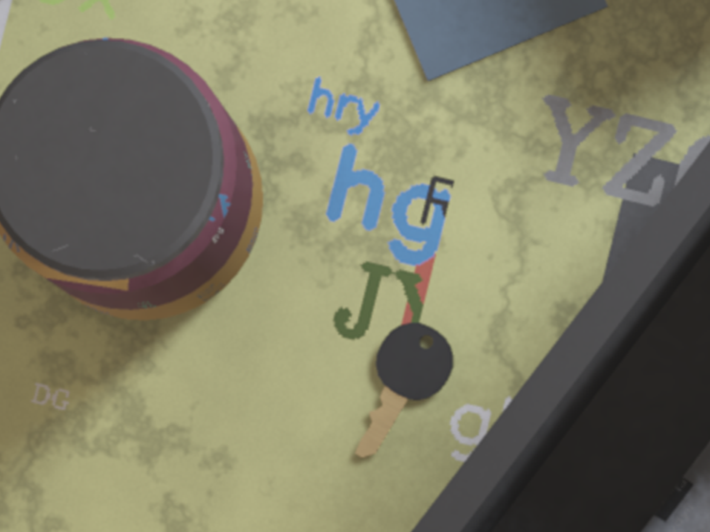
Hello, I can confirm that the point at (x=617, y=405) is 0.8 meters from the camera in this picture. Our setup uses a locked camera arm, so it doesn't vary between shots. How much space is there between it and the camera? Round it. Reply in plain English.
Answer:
That's given as 0.8 meters.
